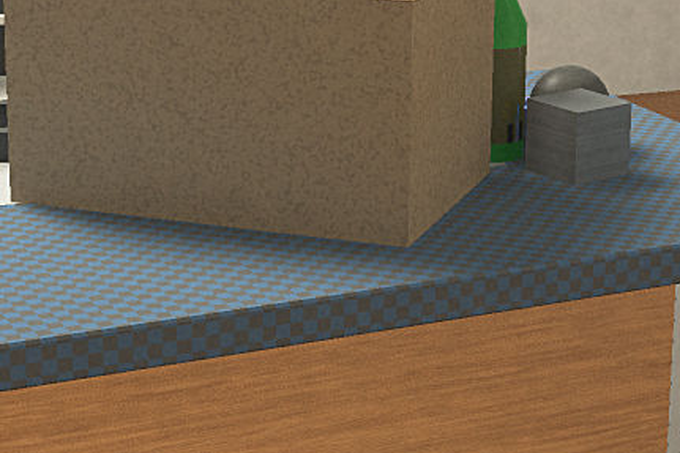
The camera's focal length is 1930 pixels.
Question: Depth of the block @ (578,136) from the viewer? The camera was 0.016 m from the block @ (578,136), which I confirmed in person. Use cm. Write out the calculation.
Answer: 0.016 m can't be right, so I'll go by the picture.
True span ≈ 7.9 cm
Opposite edges: (525, 134), (628, 139)
Span in the image = √((628 - 525)² + (139 - 134)²) = 103 px
Depth = focal length · true span / span in the image = 1930 · 7.9 / 103 = 148.0 cm
